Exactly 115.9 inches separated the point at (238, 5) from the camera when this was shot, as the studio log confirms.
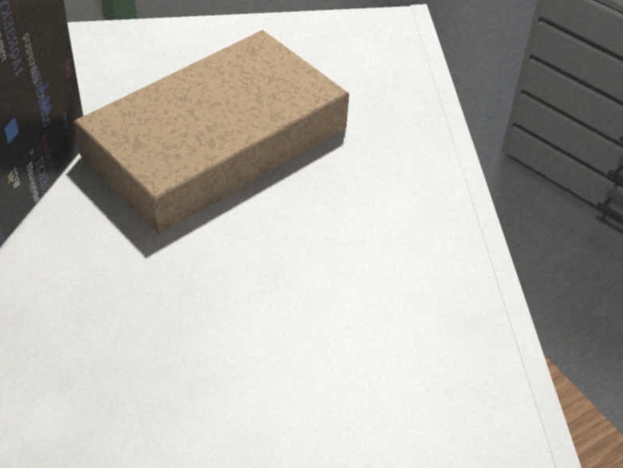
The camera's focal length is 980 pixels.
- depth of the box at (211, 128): 20.5 inches.
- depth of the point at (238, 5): 115.9 inches.
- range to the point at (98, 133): 20.3 inches.
